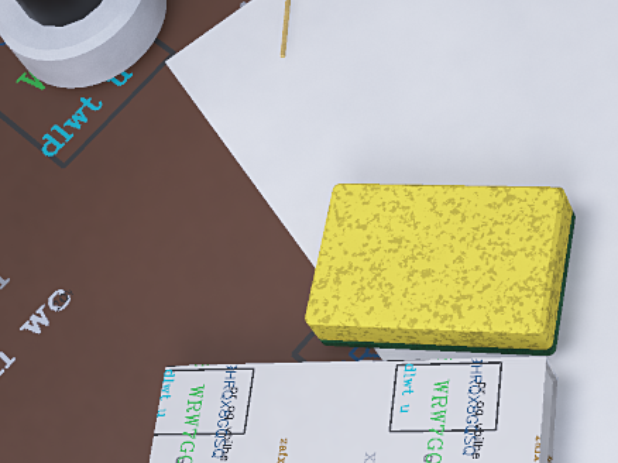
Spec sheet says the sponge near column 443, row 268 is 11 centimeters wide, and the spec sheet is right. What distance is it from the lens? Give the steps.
Actual span ≈ 11.0 cm (given)
Opposite edges: (436, 350), (444, 185)
Apparent span = √((444 − 436)² + (350 − 185)²) = 165 px
Focal length ≈ 1930 px
Depth = focal length × actual span / apparent span = 1930 × 11.0 / 165 = 128.7 cm
